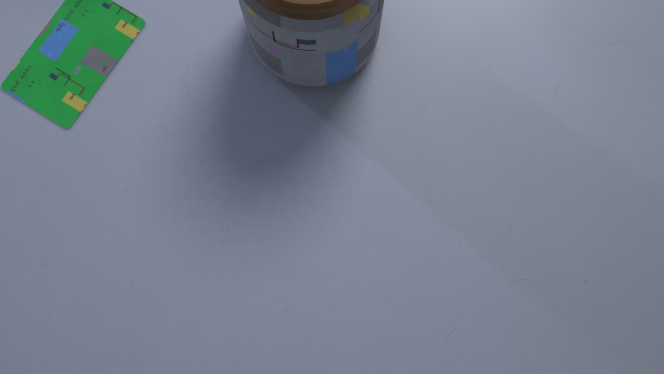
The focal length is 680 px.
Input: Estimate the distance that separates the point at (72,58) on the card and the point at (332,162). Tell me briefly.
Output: Roughly 0.179 m.
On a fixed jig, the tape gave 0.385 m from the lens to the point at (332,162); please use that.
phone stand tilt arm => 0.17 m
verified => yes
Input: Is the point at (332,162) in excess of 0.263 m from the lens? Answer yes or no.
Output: Yes
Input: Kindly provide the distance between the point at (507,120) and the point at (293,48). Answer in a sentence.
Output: I get 0.134 m.
